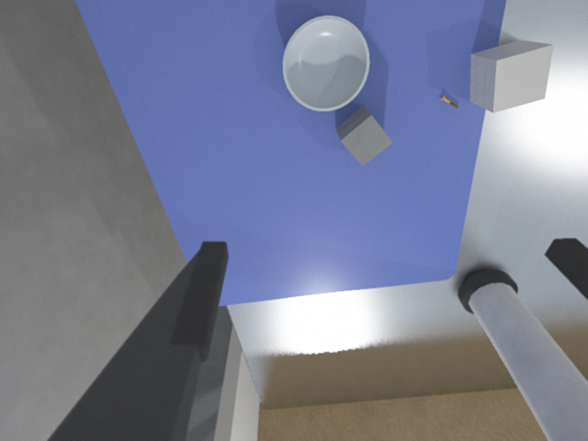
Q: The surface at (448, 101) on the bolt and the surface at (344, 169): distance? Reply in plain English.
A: From the surface at (448, 101) on the bolt to the surface at (344, 169) it is 143 millimeters.
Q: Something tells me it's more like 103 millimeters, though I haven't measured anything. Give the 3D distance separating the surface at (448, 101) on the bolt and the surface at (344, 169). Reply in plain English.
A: The surface at (448, 101) on the bolt and the surface at (344, 169) are 143 millimeters apart.
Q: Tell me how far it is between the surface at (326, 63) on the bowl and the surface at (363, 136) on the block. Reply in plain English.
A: The surface at (326, 63) on the bowl and the surface at (363, 136) on the block are 87 millimeters apart.
